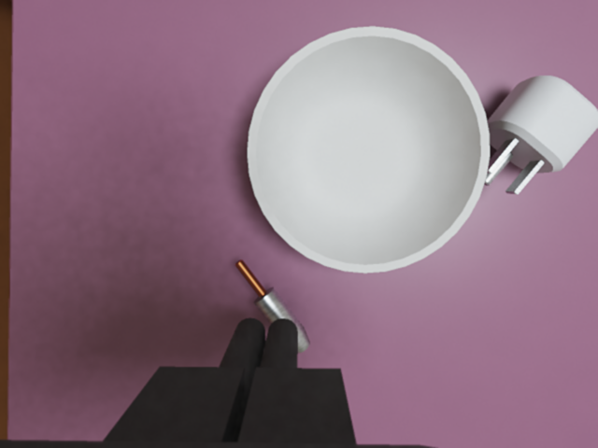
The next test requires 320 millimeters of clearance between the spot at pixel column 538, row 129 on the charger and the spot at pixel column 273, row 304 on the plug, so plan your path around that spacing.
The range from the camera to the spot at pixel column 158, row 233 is 158 millimeters.
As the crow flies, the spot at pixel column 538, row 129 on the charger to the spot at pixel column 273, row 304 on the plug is 118 millimeters.
